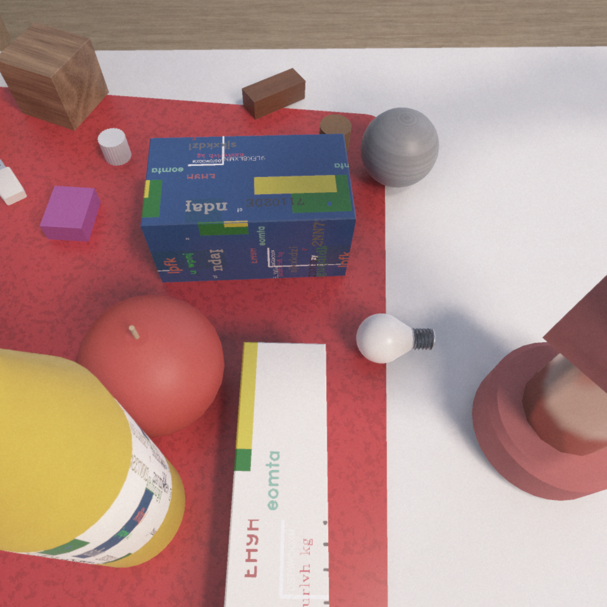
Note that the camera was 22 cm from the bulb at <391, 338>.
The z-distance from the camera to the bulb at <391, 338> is 22 cm.
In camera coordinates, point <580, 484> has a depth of 19 cm.
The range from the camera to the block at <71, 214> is 26 cm.
